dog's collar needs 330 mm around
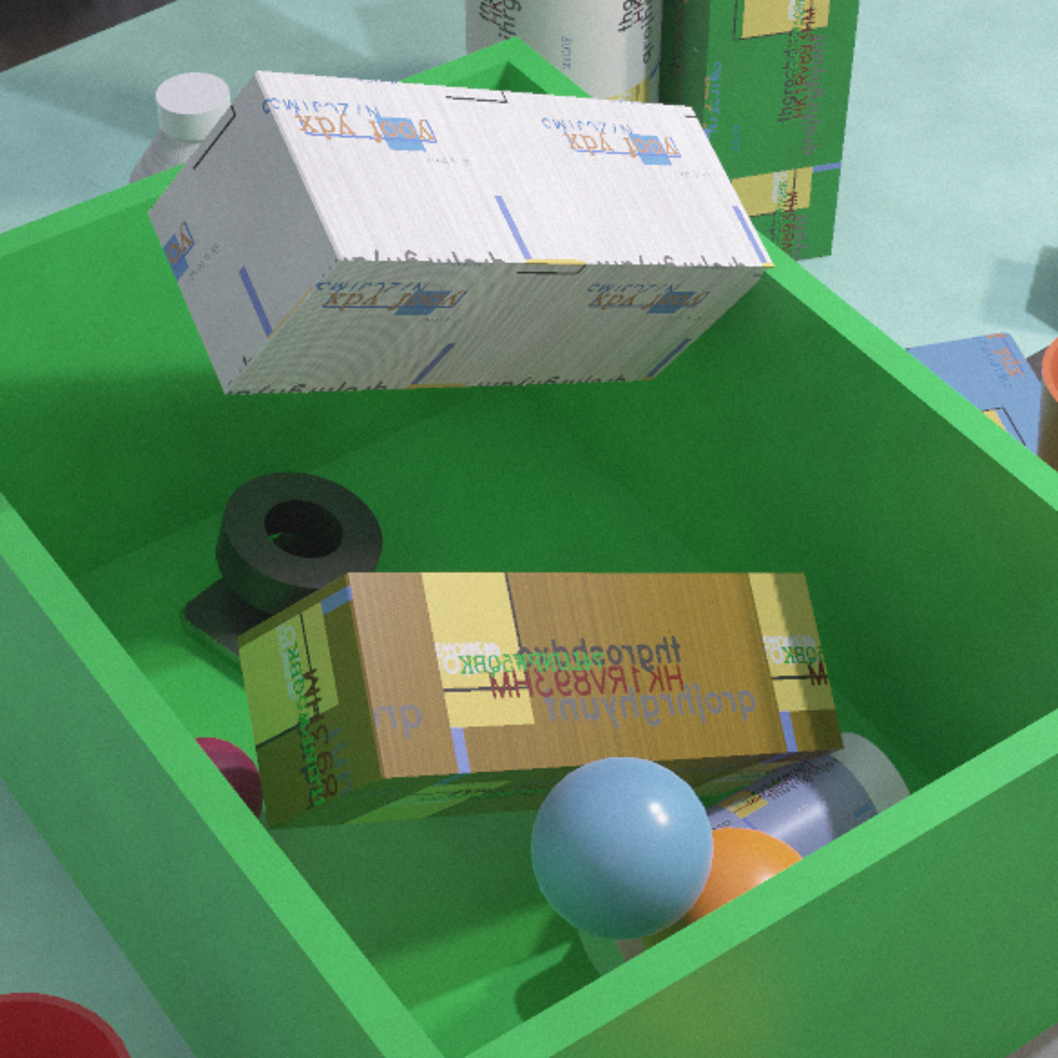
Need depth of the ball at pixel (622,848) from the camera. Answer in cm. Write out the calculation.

Actual size ≈ 5.5 cm
Edges: (531, 848), (712, 848)
Apparent size = 712 - 531 = 181 px
Focal length ≈ 2390 px
Depth = focal length × actual size / apparent size = 2390 × 5.5 / 181 = 72.6 cm
